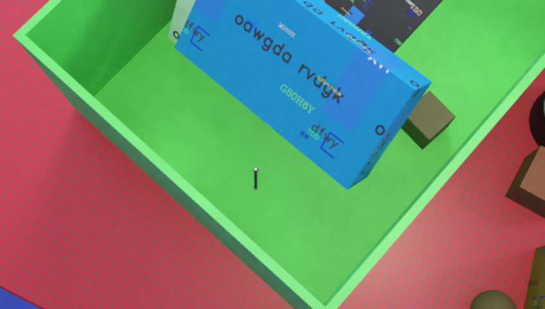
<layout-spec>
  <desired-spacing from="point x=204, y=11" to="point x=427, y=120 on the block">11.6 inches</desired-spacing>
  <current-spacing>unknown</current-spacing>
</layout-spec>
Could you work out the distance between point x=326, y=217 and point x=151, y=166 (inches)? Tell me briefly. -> Close to 7.4 inches.
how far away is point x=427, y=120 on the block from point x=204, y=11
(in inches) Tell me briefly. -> Roughly 8.9 inches.
